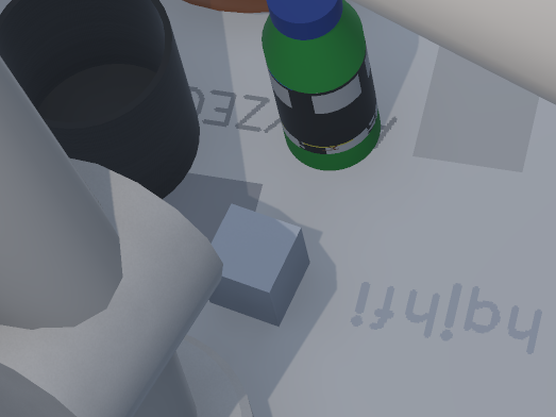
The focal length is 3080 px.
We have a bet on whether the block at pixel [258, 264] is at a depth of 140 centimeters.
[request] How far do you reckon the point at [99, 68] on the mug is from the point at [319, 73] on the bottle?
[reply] 14.2 centimeters
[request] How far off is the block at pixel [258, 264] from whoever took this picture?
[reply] 127.5 centimeters
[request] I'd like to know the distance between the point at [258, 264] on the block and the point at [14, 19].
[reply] 14.8 centimeters
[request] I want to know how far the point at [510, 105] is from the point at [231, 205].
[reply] 13.5 centimeters
